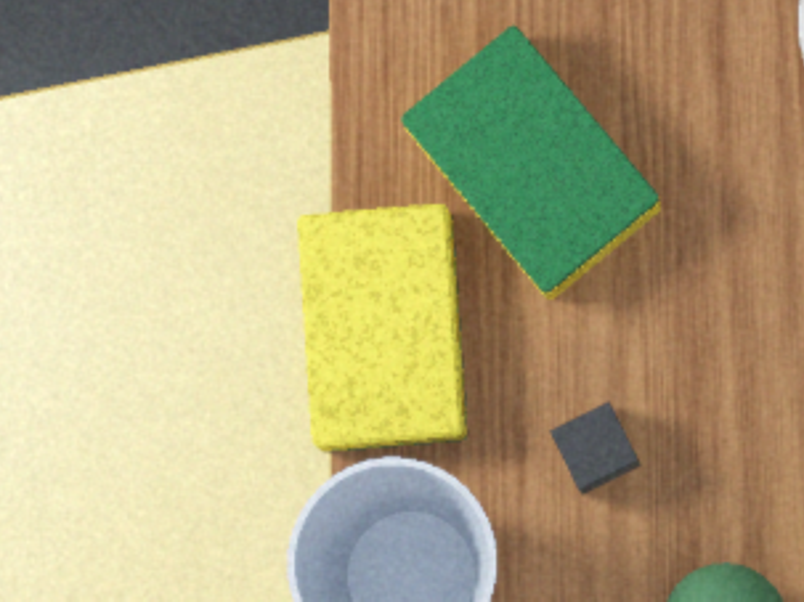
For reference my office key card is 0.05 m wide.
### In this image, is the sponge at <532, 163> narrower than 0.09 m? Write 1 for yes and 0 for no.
1

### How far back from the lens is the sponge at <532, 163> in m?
2.3

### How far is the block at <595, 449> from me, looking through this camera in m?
2.28

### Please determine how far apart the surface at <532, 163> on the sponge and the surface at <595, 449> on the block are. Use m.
0.13

